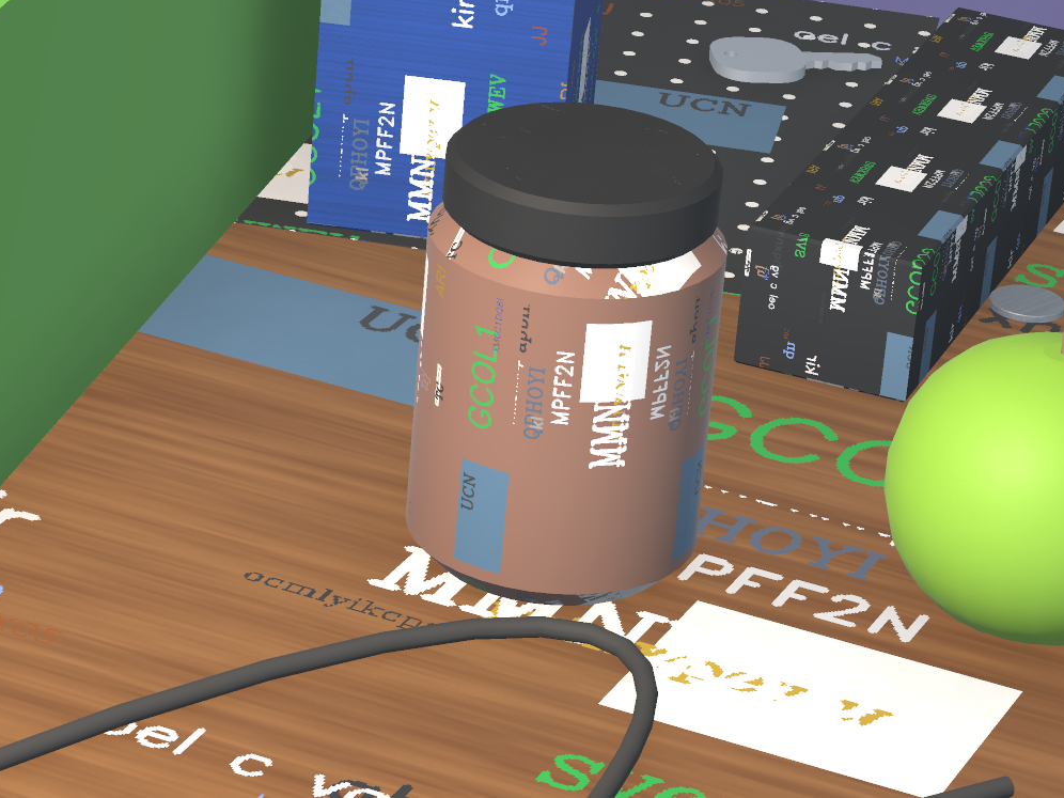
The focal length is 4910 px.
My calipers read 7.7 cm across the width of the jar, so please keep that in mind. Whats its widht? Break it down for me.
Actual size ~ 7.7 cm (as stated)
No estimate is needed, so the answer is 7.7 cm.
